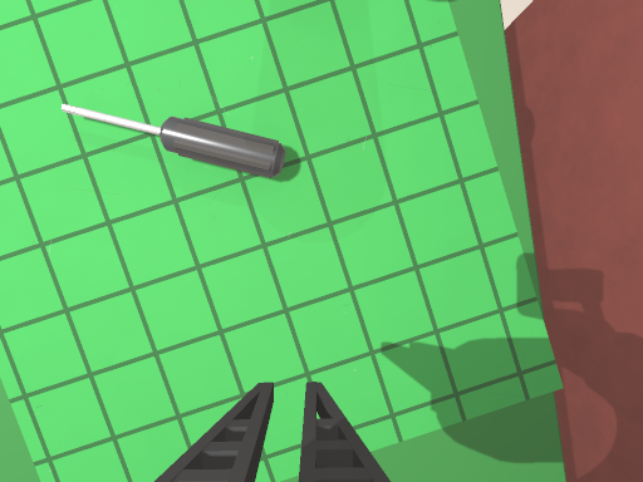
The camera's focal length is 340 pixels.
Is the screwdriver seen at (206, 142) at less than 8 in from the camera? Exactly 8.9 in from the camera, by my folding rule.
no

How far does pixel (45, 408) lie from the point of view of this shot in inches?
10.1

